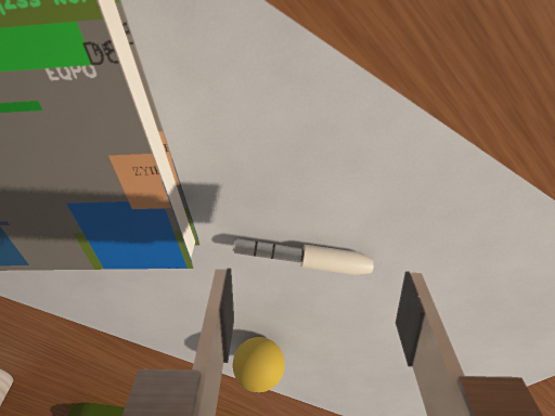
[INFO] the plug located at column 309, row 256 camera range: 18.1 centimeters
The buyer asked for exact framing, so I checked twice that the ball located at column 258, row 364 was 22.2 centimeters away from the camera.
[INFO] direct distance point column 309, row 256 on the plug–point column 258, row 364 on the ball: 7.6 centimeters
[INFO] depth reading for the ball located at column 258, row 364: 22.2 centimeters
